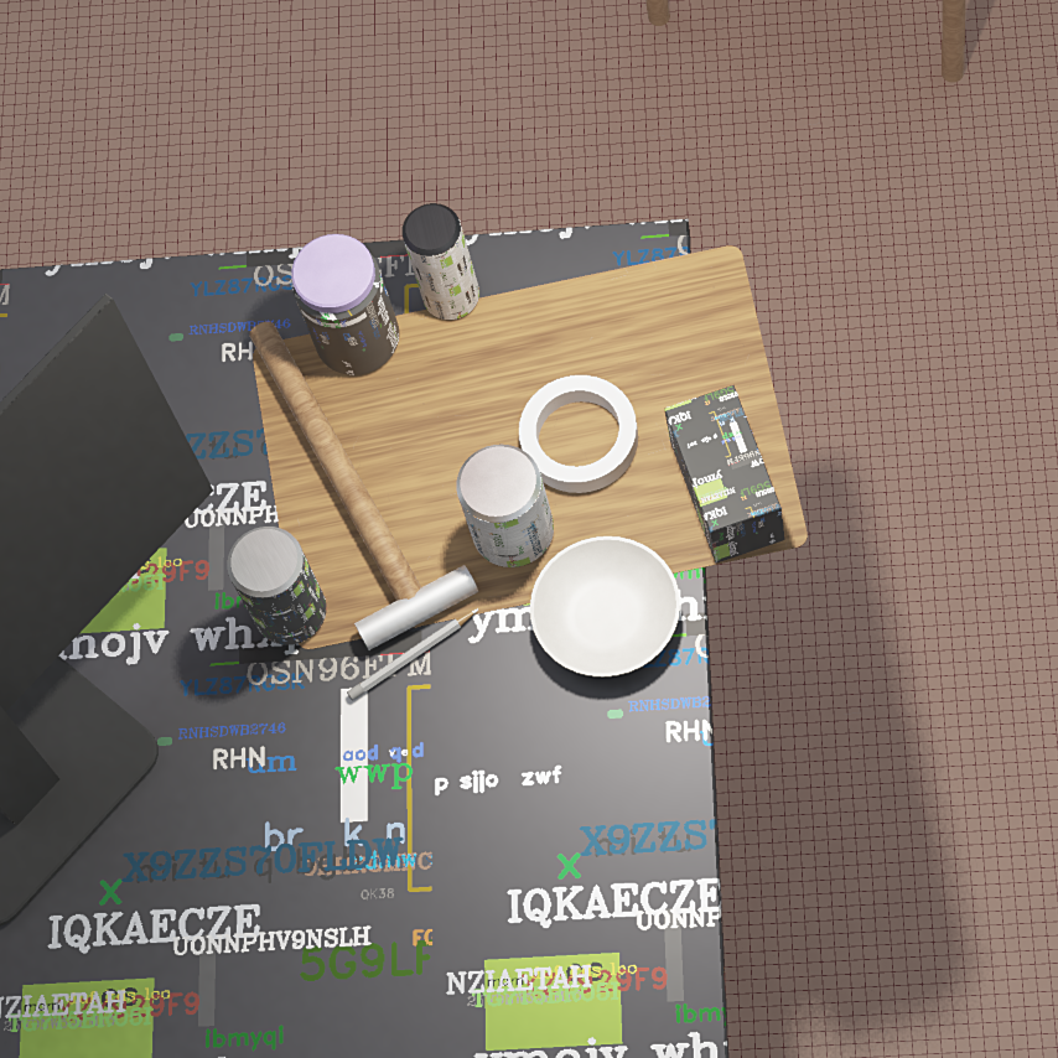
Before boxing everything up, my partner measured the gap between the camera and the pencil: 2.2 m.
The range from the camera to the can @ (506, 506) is 2.1 m.
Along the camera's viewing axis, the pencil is 2.2 m out.
